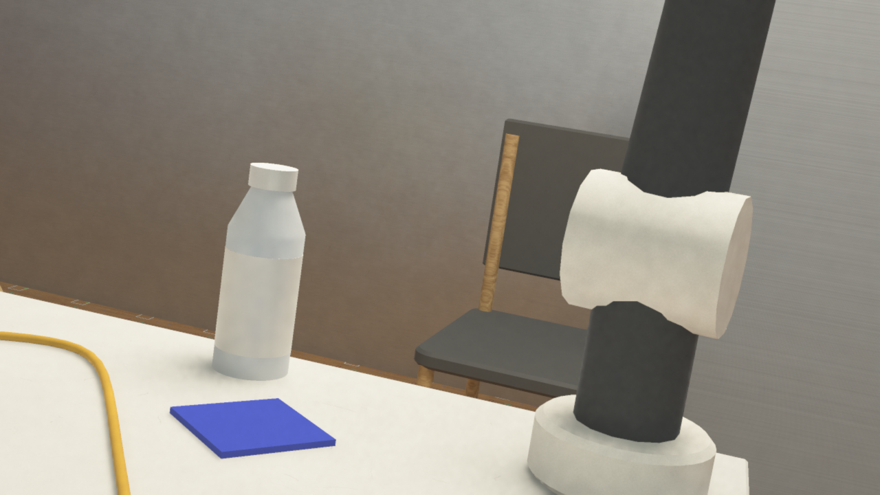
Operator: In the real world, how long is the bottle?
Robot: The span of the bottle along its longest direction is 5.4 inches.
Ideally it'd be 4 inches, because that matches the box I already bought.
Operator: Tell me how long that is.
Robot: Along its longest axis, the bottle measures 5.4 inches.
